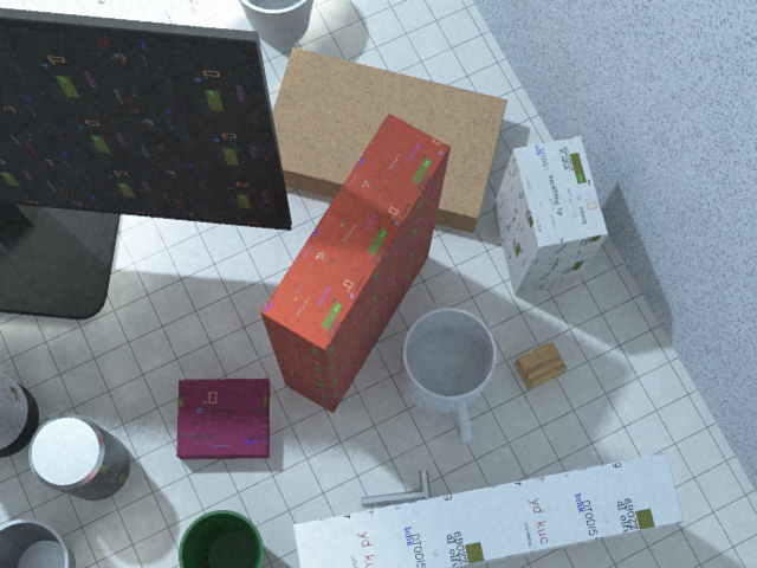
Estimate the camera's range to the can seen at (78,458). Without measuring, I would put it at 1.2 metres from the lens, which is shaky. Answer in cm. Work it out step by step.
Real span ~ 6.2 cm
Edges: (63, 491), (96, 425)
Apparent span = sqrt((96 - 63)**2 + (491 - 425)**2) = 74 px
Focal length ~ 1120 px
Depth = focal length * real span / apparent span = 1120 * 6.2 / 74 = 93.8 cm
